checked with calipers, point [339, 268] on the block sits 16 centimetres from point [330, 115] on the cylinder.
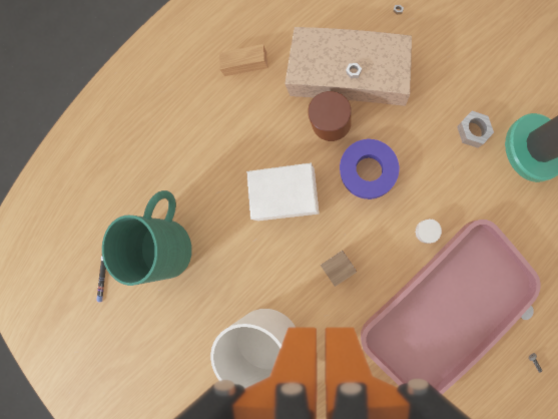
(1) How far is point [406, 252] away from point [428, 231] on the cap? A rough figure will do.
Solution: 4 centimetres
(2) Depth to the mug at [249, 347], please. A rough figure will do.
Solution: 40 centimetres
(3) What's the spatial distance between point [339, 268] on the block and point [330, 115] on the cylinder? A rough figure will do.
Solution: 16 centimetres
